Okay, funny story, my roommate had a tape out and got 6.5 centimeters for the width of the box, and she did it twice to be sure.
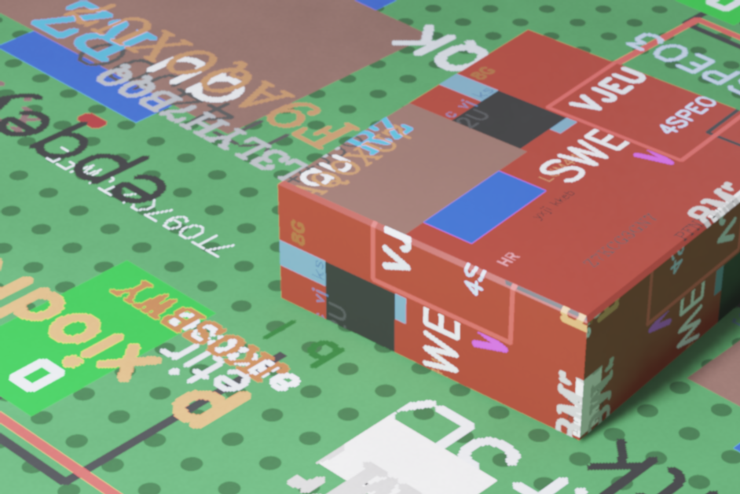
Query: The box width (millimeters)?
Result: 65
